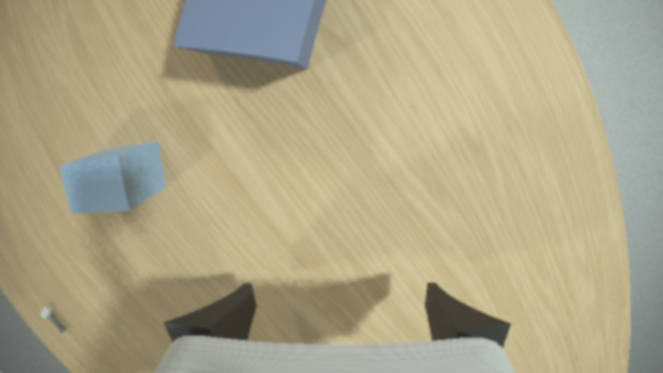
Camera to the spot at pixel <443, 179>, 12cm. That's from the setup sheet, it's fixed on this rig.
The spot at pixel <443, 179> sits 12cm from the camera.
